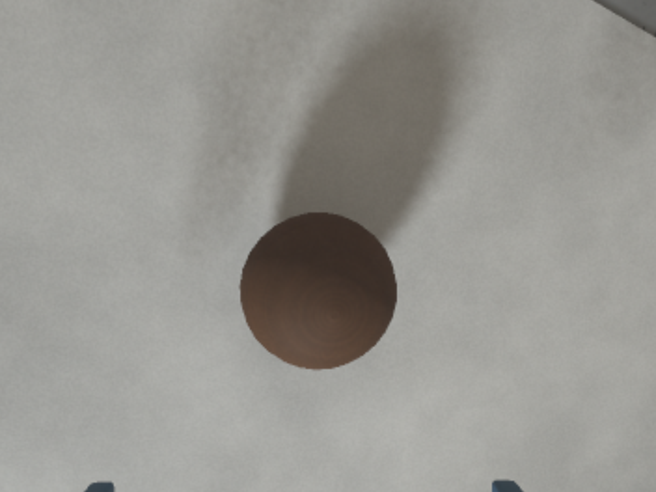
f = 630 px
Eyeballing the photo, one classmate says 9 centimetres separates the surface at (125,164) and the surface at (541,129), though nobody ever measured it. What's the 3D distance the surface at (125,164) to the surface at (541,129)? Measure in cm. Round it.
12 centimetres
